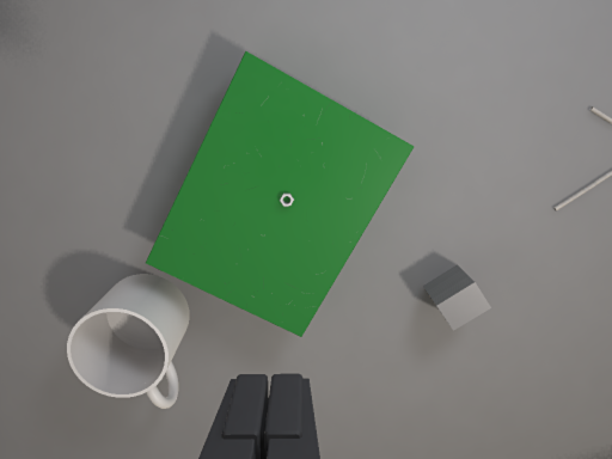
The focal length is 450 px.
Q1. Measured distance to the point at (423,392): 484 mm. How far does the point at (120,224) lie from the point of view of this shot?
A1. 427 mm

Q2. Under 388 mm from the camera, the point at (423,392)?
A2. No

